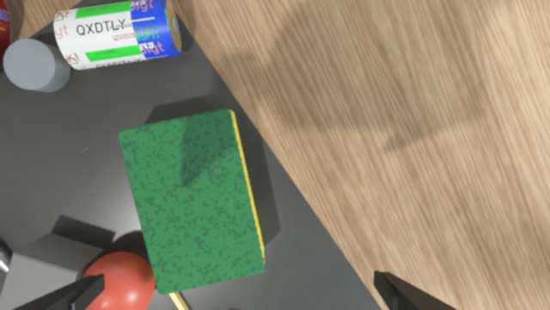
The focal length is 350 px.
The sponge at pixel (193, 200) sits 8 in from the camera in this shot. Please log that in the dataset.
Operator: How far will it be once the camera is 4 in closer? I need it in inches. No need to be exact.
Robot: Going by the figure you gave, it's 4 in.
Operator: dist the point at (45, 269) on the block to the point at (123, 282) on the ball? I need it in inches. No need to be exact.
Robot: Straight line: 2 in.
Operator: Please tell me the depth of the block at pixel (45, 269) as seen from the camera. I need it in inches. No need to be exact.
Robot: Depth: 8 in.
